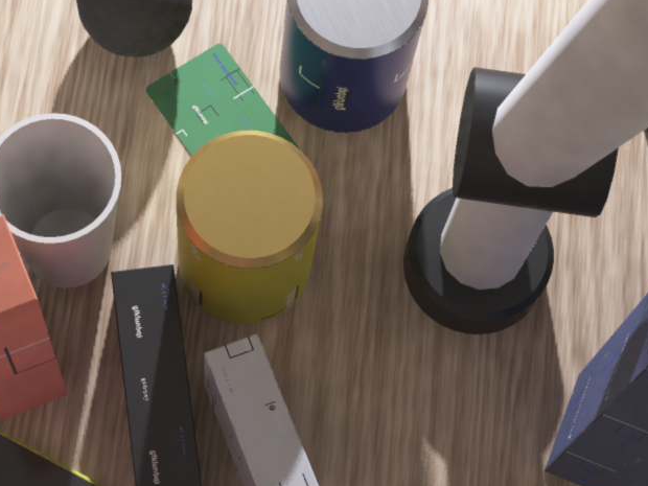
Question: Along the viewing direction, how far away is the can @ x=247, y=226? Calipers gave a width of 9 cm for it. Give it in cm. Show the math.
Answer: Actual size ≈ 9.0 cm (given)
Opposite edges: (177, 227), (318, 227)
Size in the image = 318 - 177 = 141 px
Focal length ≈ 1720 px
Distance = focal length × actual size / size in the image = 1720 × 9.0 / 141 = 109.8 cm
